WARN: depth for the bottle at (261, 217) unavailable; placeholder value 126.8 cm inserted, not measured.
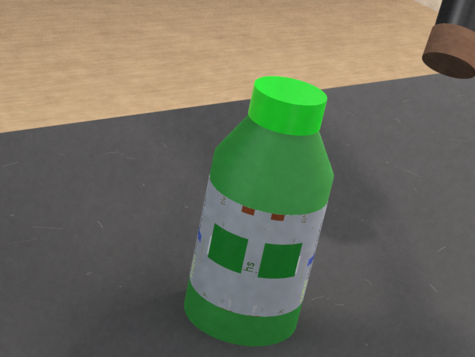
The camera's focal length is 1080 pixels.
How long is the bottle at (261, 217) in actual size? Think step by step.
Distance from the camera ≈ 44.9 cm
Edges: (234, 343), (293, 78)
Size in pixels = √((293 − 234)² + (343 − 78)²) = 271 px
Real size = distance from the camera × size in pixels ÷ focal length = 44.9 × 271 ÷ 1080 = 11.3 cm
